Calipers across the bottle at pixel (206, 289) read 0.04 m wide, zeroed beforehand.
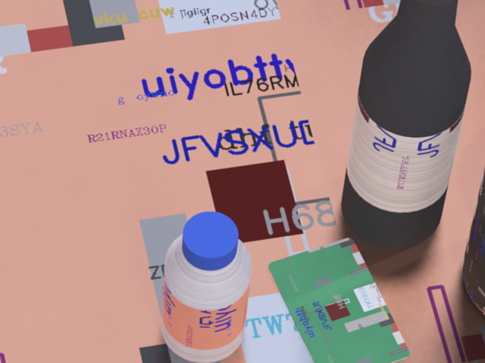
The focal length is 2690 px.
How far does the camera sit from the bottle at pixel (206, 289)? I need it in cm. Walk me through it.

True size ≈ 4.0 cm (your figure)
Endpoints: (163, 283), (249, 290)
Size in the image = √((249 - 163)² + (290 - 283)²) = 86 px
Depth = focal length · true size / size in the image = 2690 · 4.0 / 86 = 125.1 cm
